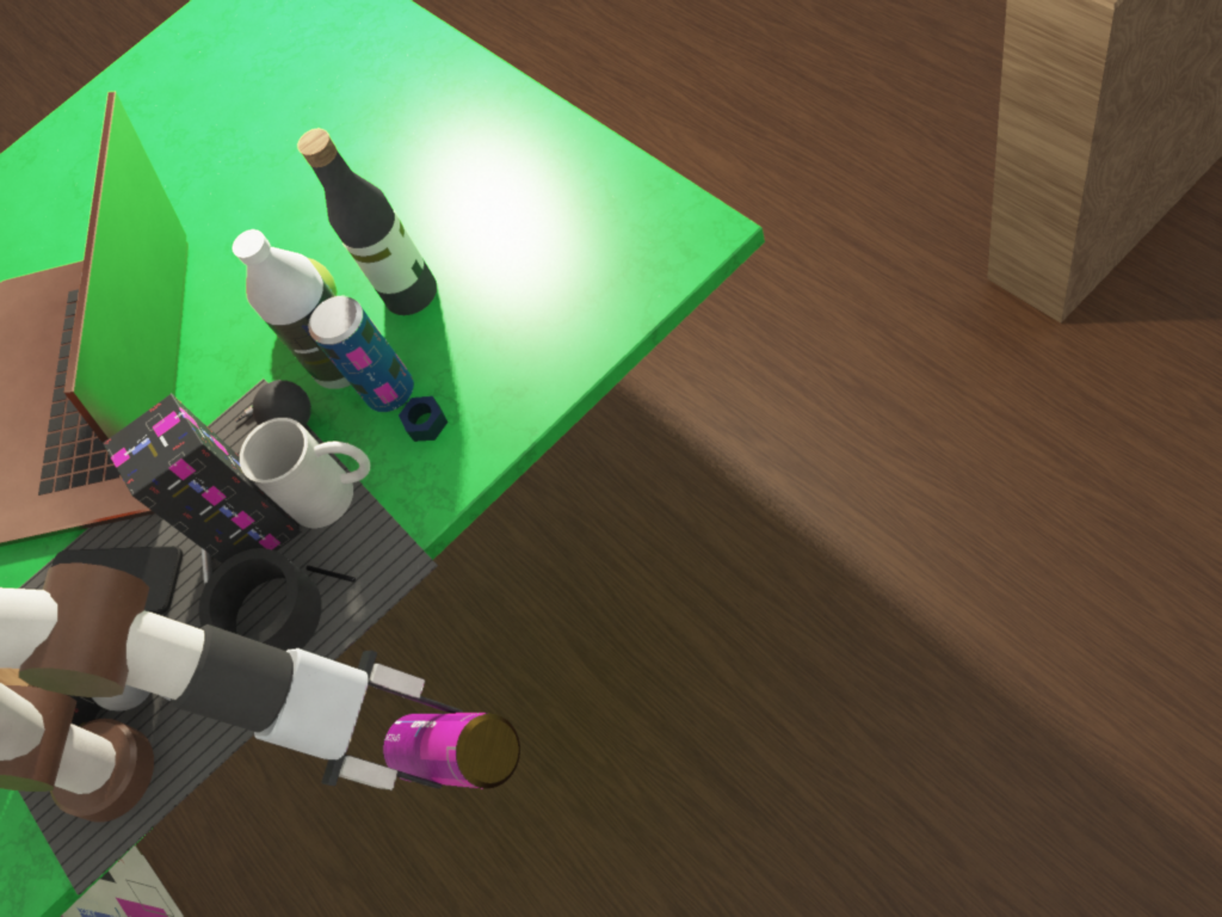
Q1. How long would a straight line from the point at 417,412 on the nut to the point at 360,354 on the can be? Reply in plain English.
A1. Approximately 9.6 centimetres.

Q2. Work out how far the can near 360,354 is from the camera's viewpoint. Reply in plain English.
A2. The depth is 110.1 centimetres.

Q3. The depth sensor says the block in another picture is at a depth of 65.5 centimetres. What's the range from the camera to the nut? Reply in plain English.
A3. Its depth is about 117.2 centimetres.

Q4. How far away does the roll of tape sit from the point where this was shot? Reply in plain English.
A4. 111.1 centimetres from the camera.

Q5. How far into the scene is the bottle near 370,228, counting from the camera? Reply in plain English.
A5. Roughly 112.6 centimetres.

